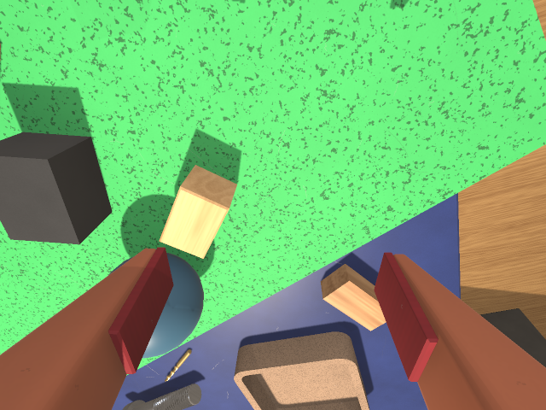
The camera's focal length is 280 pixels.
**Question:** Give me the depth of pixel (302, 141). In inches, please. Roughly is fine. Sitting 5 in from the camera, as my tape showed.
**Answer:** 5 in

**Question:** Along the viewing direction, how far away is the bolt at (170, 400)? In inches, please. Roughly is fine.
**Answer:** approximately 9 in

